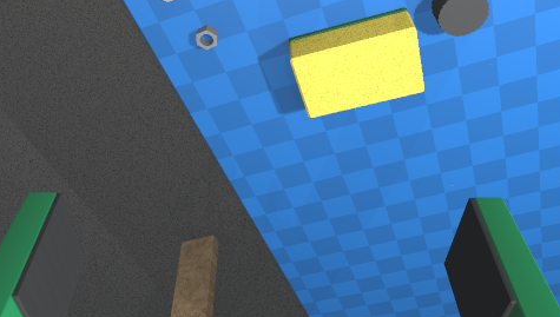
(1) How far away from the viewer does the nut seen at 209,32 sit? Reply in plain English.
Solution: The camera sees the nut seen at 209,32 at a depth of 468 mm.
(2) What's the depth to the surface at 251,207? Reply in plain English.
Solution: The z-distance from the camera to the surface at 251,207 is 661 mm.
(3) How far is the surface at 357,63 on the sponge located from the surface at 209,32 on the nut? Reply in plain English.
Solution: The distance from the surface at 357,63 on the sponge to the surface at 209,32 on the nut is 142 mm.
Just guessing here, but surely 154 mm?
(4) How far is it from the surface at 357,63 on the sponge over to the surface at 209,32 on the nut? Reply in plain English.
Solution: The vector from the surface at 357,63 on the sponge to the surface at 209,32 on the nut has a length of 142 mm.
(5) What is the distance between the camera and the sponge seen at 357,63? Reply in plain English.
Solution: The sponge seen at 357,63 sits 461 mm from the camera.
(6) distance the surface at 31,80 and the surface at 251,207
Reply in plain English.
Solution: A string stretched from the surface at 31,80 to the surface at 251,207 would measure 1236 mm.
